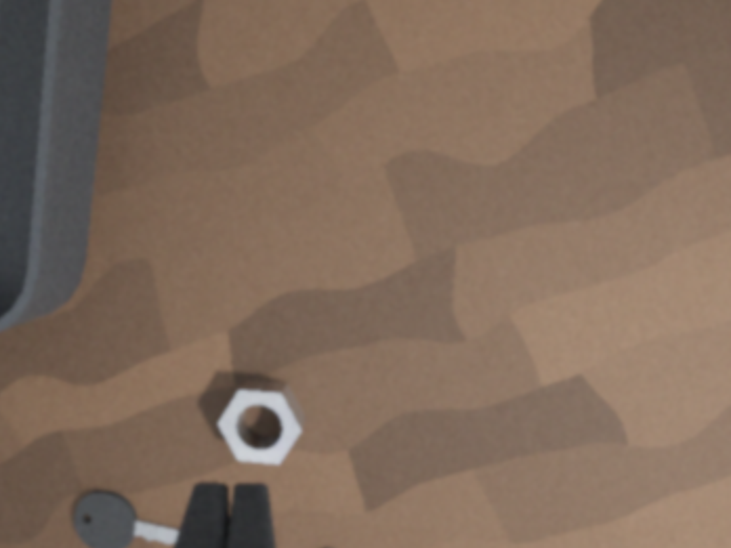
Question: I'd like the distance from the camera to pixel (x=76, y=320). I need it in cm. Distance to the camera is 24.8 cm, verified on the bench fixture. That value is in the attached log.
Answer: Based on your figure, 24.8 cm.

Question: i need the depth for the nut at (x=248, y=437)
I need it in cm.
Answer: 24.3 cm from the camera.

